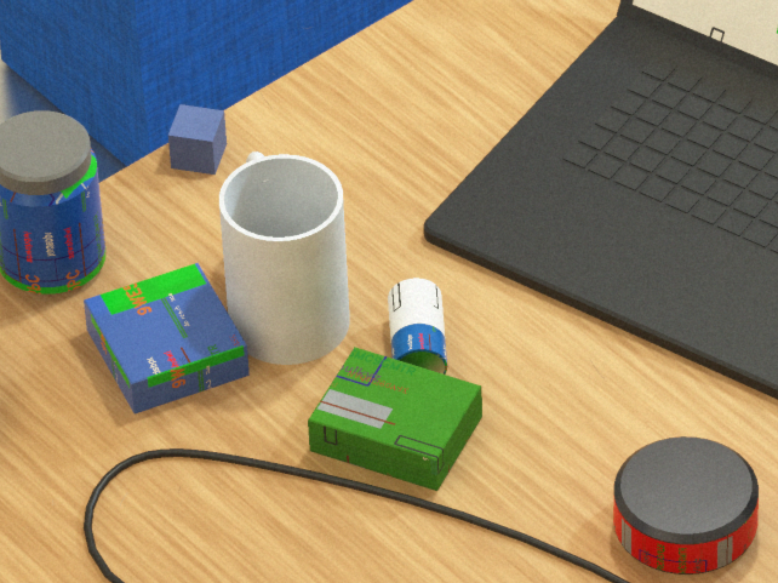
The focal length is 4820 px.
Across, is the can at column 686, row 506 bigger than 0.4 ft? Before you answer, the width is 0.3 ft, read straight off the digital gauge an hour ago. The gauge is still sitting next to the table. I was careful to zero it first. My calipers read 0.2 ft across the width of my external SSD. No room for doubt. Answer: No
